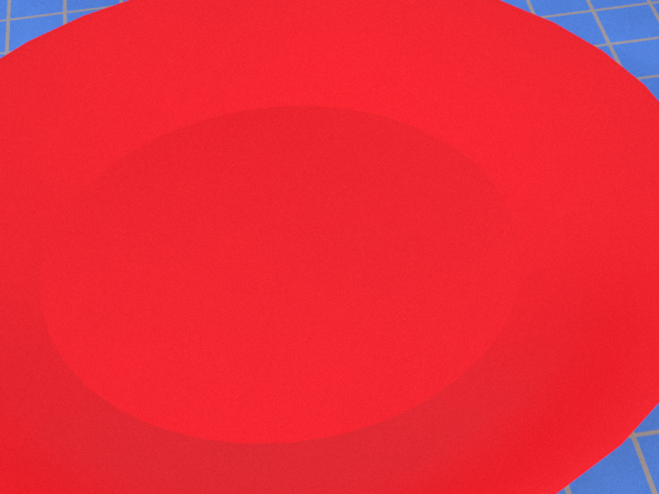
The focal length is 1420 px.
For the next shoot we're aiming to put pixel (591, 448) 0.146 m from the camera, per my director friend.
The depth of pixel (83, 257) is 0.387 m.
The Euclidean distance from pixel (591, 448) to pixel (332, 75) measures 0.167 m.
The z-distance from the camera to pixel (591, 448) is 0.309 m.
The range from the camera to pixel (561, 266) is 0.368 m.
